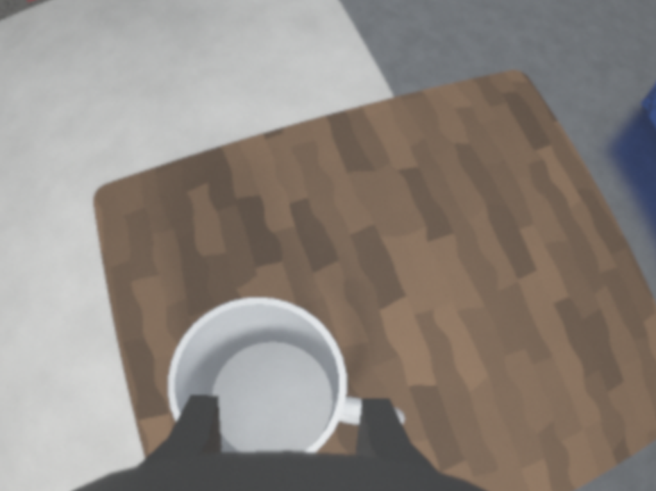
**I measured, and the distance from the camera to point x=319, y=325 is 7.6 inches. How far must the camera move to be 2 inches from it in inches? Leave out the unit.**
5.6

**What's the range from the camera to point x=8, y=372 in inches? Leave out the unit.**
10

